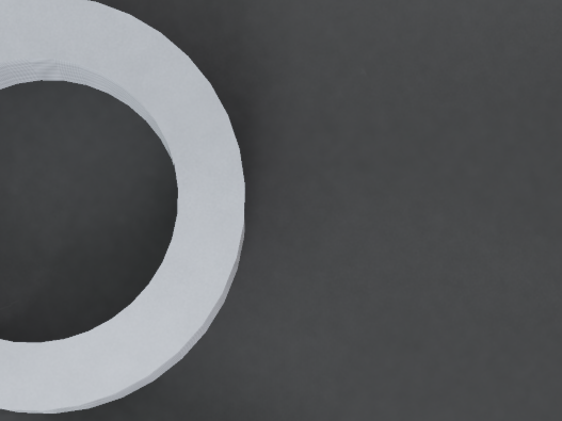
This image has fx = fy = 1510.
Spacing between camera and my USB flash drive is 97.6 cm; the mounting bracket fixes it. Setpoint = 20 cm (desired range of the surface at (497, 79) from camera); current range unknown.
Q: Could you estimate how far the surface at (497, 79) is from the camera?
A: 42.6 cm, roughly.
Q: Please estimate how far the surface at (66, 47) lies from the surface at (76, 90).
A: roughly 2.5 cm
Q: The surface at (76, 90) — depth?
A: Around 42.3 cm.
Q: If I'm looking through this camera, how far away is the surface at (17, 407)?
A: 38.4 cm or so.
